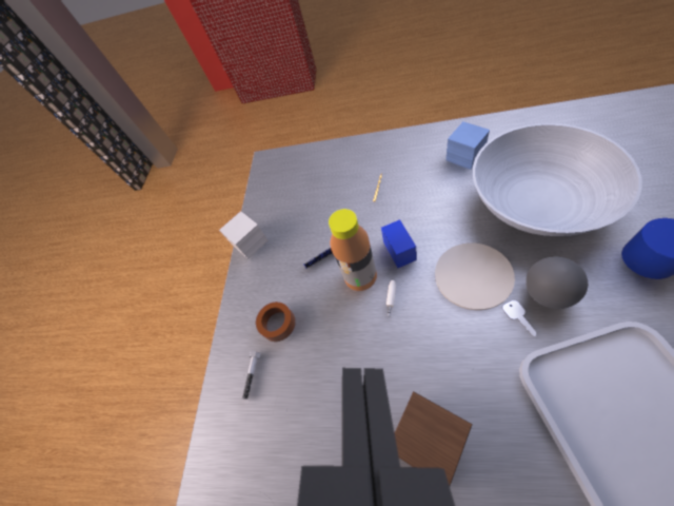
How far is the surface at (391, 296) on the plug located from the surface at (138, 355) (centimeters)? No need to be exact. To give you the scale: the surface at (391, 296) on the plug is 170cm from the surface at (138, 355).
170cm
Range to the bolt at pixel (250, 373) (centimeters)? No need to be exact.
43cm
